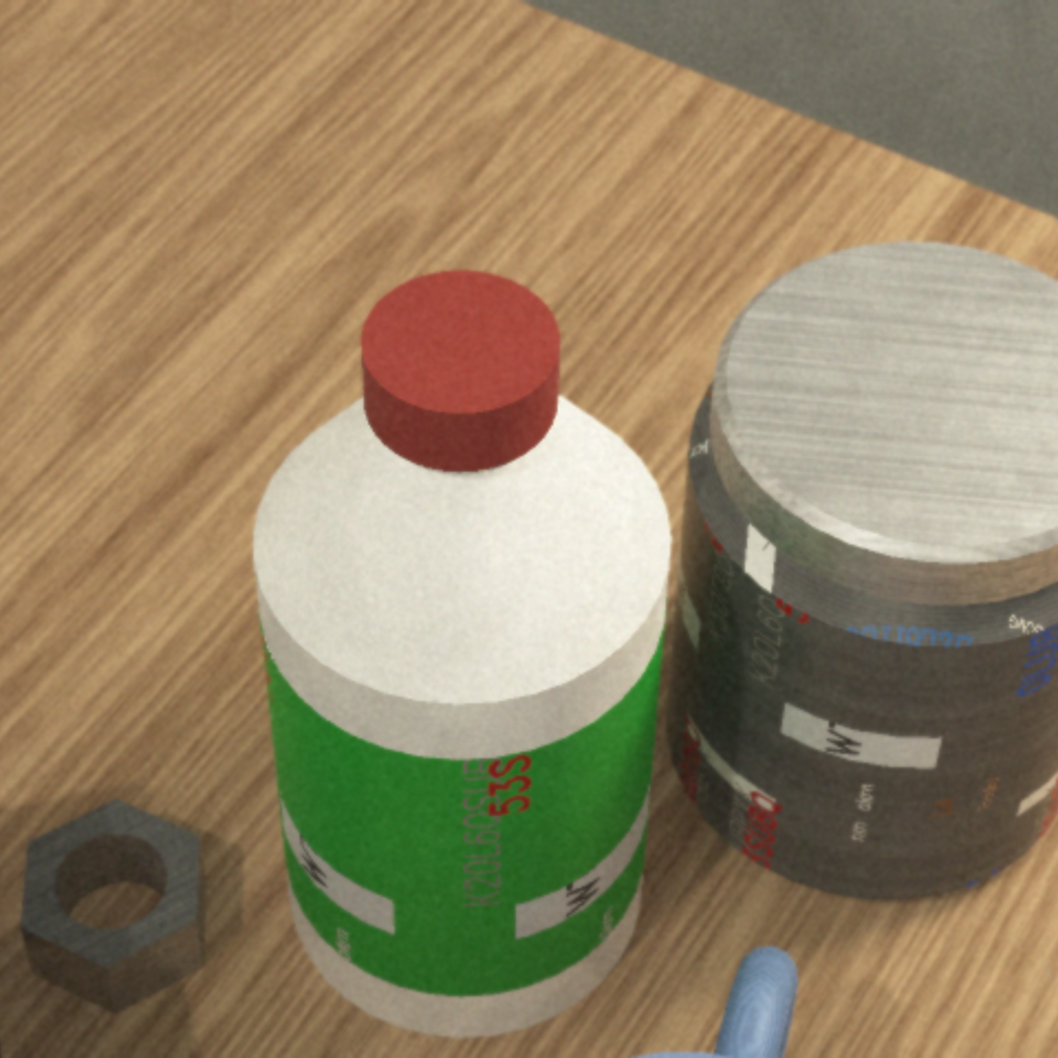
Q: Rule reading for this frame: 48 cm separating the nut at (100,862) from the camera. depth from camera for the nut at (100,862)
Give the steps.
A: Depth = 48.0 cm (from the question)
Answer: 48.0 cm
